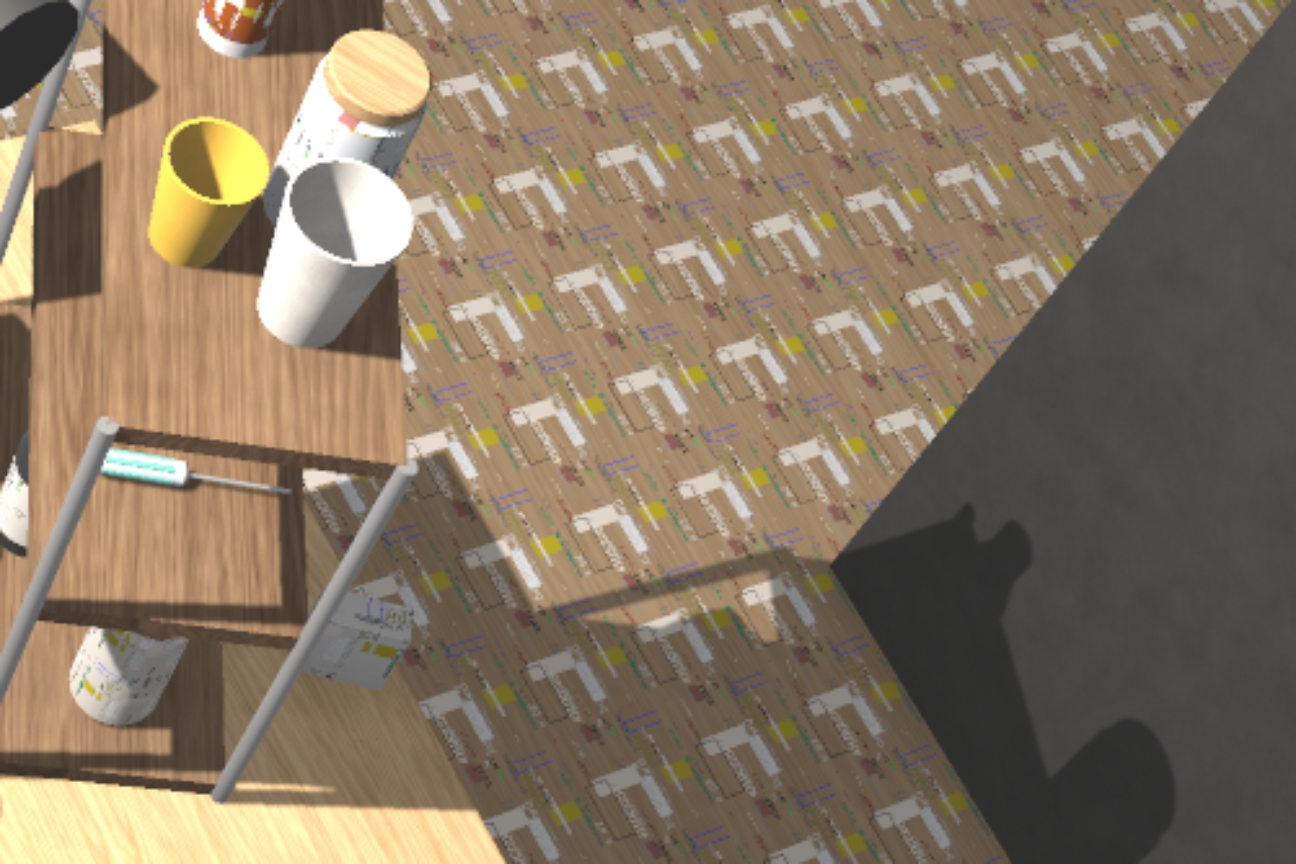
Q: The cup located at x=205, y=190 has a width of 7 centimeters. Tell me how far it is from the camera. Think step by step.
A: Physical span = 7.0 cm (from the question)
Opposite edges: (161, 164), (240, 219)
Span in the image = √((240 - 161)² + (219 - 164)²) = 96 px
Focal length ≈ 3140 px
Distance = focal length · physical span / span in the image = 3140 · 7.0 / 96 = 229.0 cm
